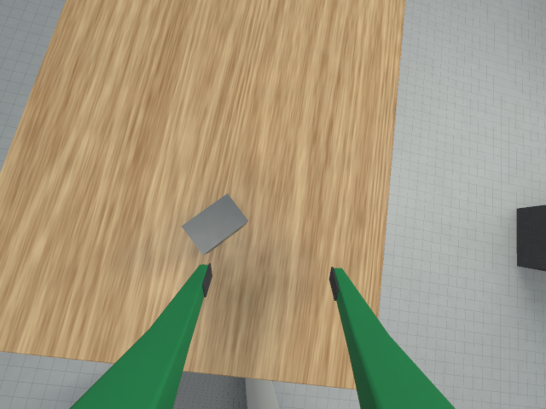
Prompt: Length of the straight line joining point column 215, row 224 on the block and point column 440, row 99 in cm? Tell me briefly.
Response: 156.2 cm

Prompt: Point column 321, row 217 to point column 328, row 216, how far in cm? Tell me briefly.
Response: I get 1.2 cm.

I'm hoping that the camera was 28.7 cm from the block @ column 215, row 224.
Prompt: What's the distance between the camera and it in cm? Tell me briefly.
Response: I'd estimate 28.4 cm.

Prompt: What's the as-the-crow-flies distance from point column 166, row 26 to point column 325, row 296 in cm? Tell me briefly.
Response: Approximately 46.7 cm.

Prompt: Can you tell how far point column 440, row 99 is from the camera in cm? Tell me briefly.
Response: Around 135.1 cm.

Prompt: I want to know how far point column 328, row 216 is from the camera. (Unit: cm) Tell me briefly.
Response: Looks like 37.2 cm.

